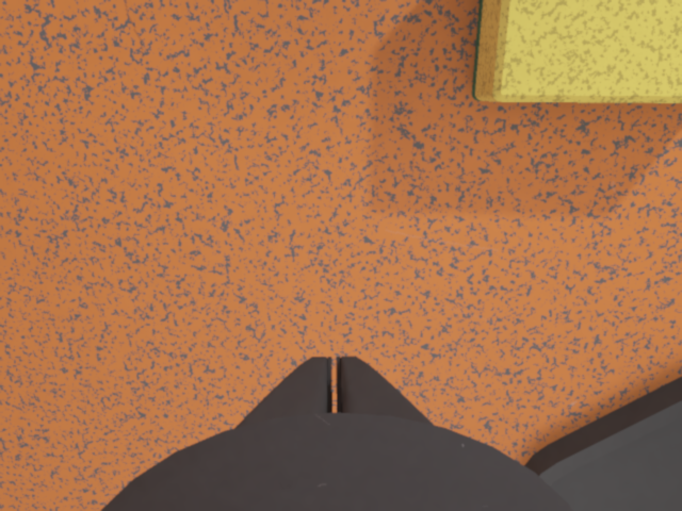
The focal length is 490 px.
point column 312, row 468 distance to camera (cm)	4.4
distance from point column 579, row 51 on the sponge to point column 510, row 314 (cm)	10.9
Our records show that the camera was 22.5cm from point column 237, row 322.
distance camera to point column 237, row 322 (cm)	22.5
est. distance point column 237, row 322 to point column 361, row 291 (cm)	5.9
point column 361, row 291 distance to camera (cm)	21.6
